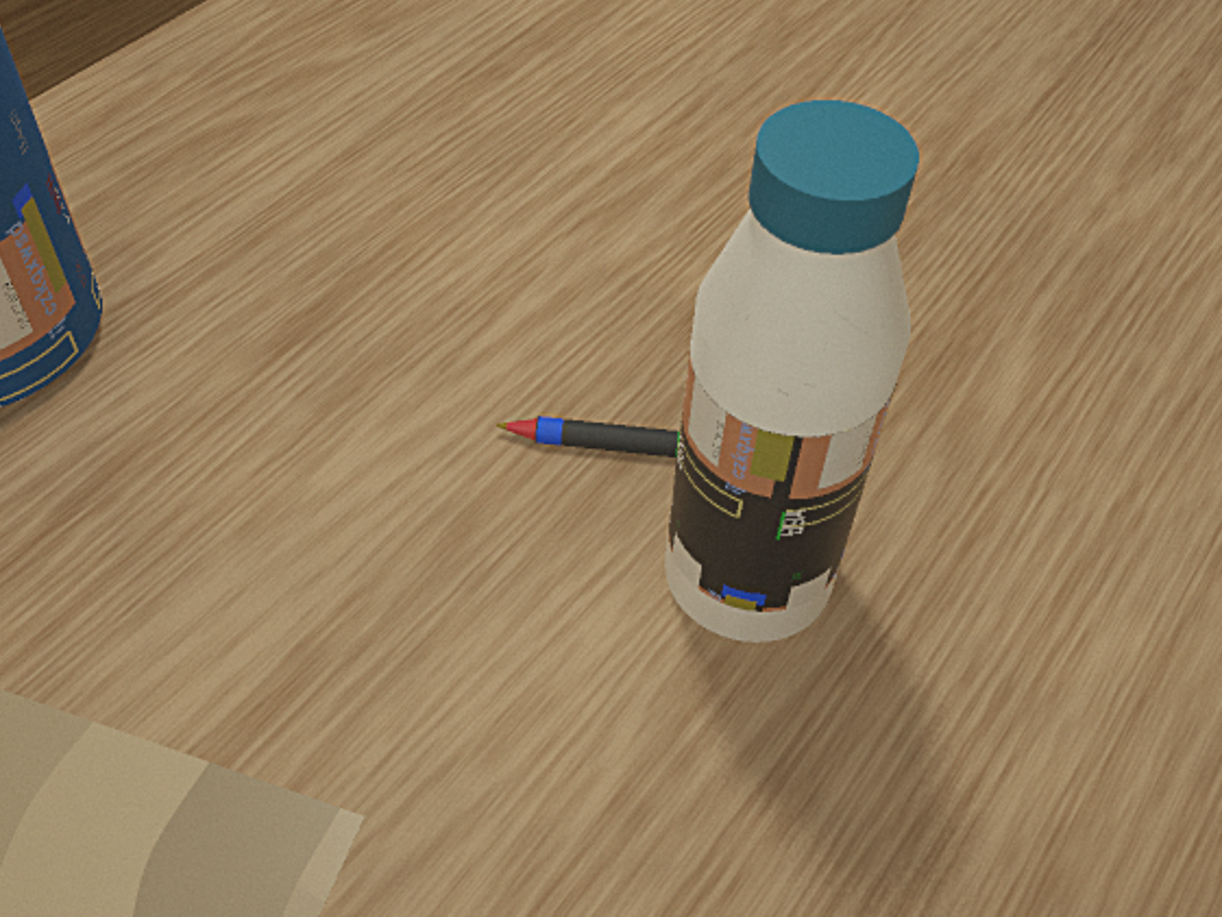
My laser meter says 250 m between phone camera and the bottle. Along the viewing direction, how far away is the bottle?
About 250 mm, going by the photo. Is 250 m a typo?

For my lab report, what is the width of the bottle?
Approximately 43 mm

